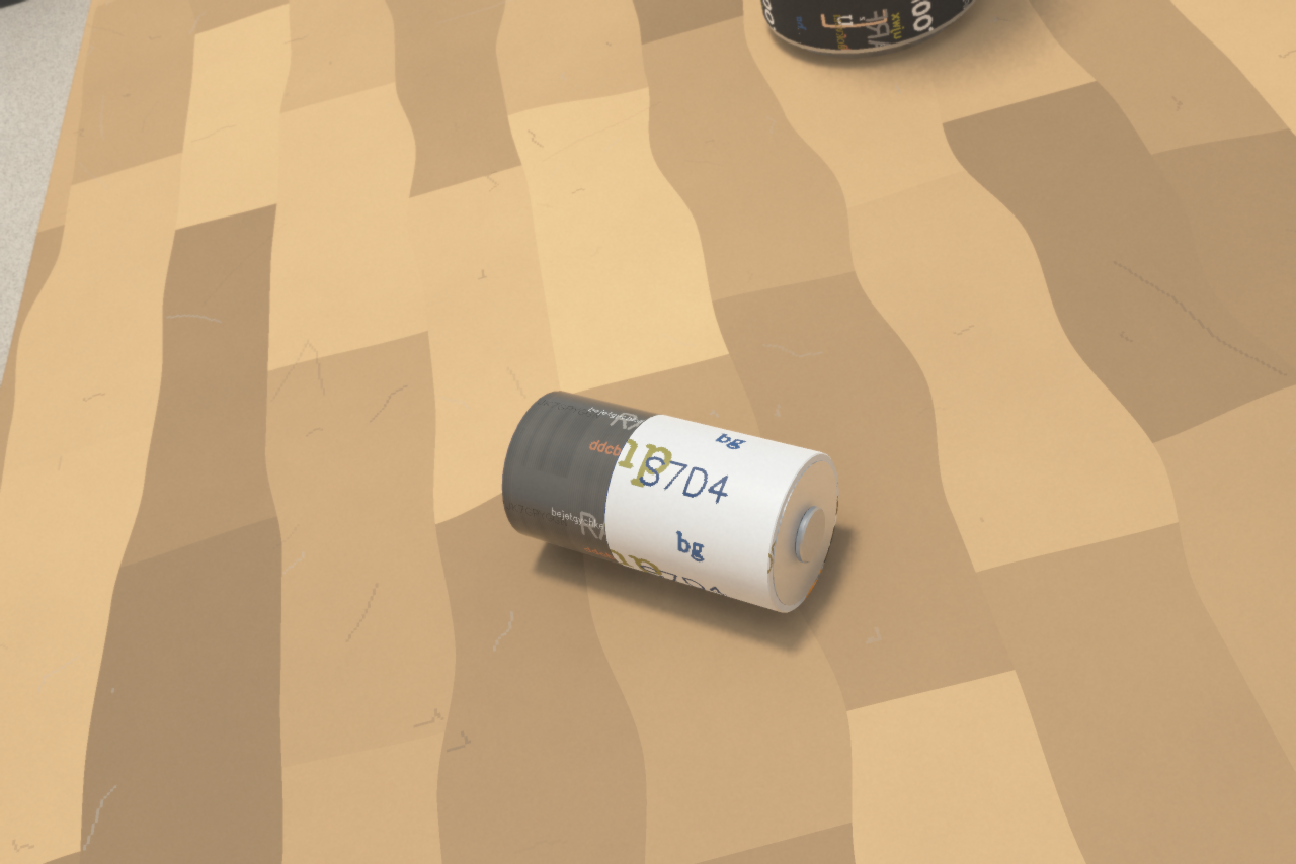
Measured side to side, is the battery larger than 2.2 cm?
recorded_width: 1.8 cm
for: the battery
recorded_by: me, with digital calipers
Nope
